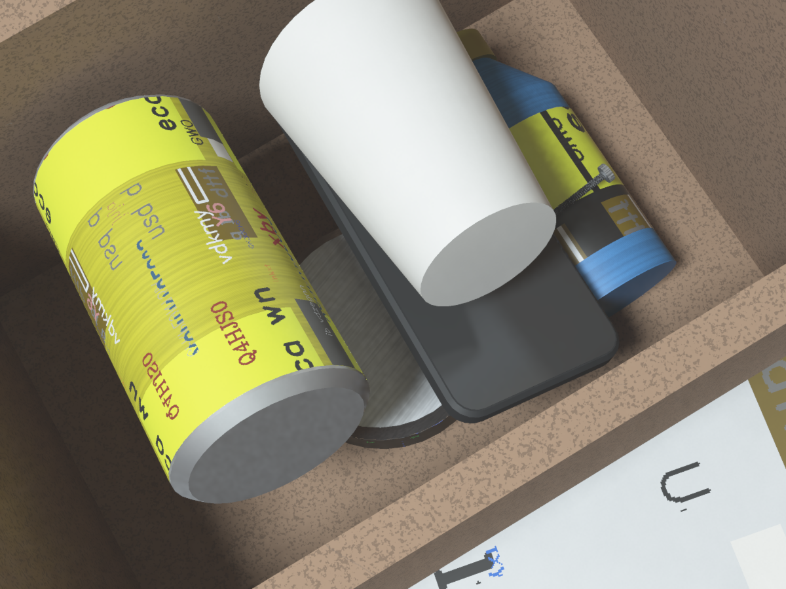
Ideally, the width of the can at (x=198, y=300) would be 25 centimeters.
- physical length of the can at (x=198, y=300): 13 centimeters.
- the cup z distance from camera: 39 centimeters.
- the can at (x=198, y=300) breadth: 6 centimeters.
